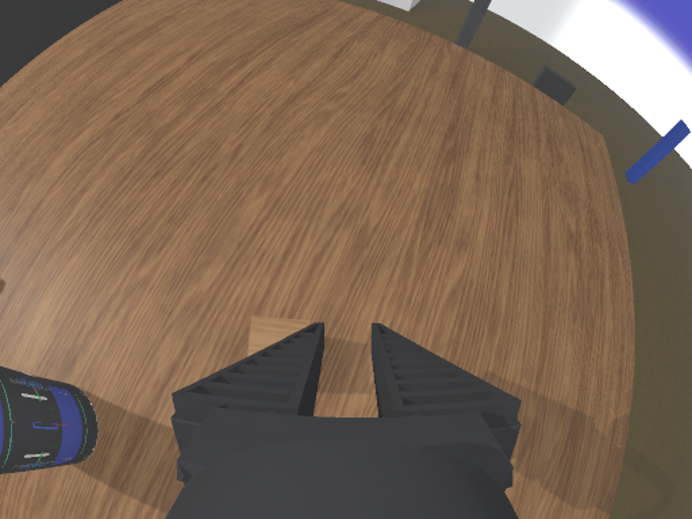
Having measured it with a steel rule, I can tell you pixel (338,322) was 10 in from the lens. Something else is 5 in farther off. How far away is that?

It works out to 15 in.

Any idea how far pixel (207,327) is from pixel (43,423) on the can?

I get 5.6 in.

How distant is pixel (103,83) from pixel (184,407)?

It comes to 18.9 in.

